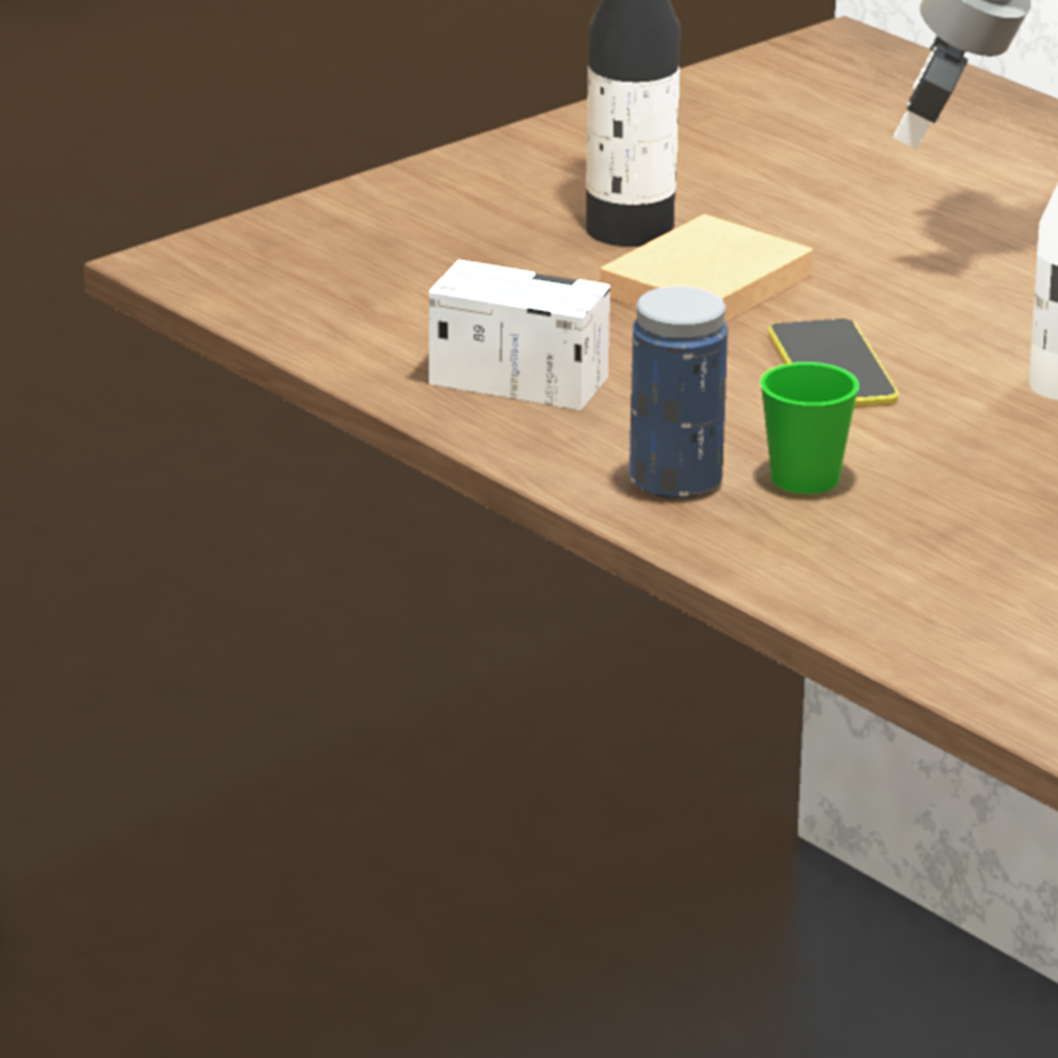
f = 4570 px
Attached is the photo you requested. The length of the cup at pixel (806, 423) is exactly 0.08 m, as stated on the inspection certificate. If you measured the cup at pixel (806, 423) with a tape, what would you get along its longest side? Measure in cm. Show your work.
Physical span ≈ 8.0 cm (given)
No estimate is needed, so the answer is 8.0 cm.
